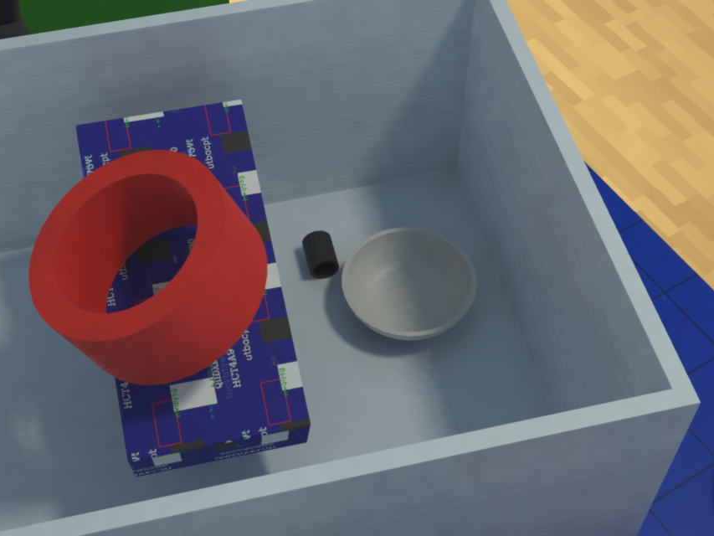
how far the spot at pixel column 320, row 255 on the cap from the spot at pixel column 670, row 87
52.6 in
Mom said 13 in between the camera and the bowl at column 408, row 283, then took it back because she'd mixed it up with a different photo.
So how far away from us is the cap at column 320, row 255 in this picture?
28.2 in
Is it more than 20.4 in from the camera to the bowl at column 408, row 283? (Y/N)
Y
